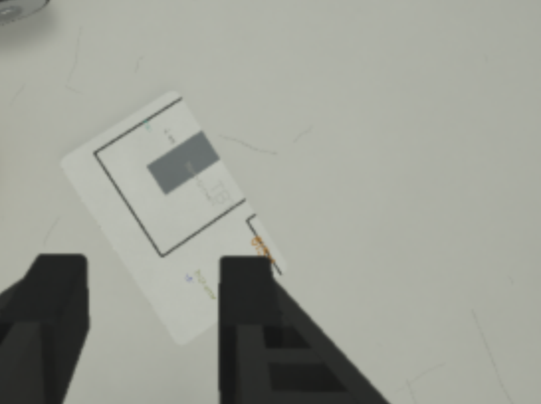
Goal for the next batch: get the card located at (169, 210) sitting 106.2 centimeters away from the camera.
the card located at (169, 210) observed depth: 27.6 centimeters
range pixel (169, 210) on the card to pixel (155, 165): 1.9 centimeters
